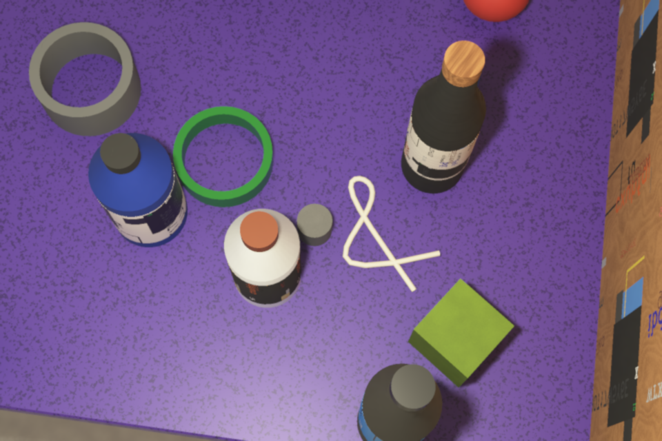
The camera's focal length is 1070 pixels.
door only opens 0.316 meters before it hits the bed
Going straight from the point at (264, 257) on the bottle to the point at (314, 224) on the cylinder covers 0.119 meters.
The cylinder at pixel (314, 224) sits 0.961 meters from the camera.
